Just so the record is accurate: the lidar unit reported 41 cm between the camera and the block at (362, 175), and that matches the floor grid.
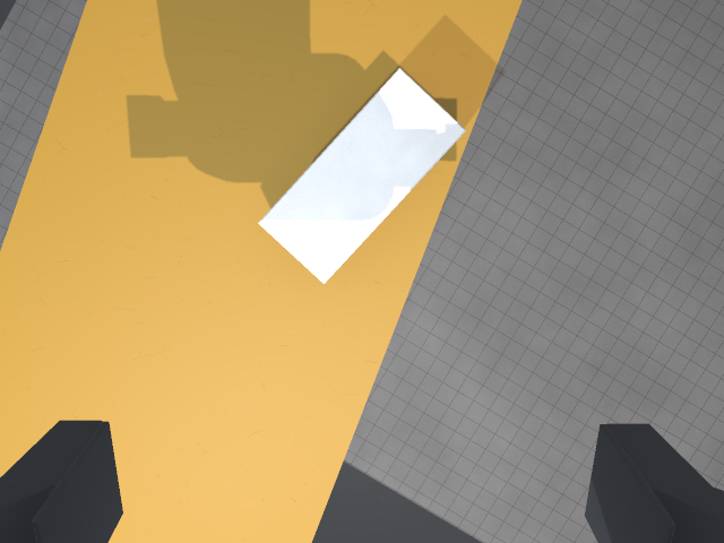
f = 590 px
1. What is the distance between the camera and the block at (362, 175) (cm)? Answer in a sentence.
That's given as 41 cm.
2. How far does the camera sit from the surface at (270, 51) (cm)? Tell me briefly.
50.5 cm.
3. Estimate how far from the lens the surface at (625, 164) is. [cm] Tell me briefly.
50.8 cm from the camera.
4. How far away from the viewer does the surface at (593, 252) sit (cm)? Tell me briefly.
Depth: 51.3 cm.
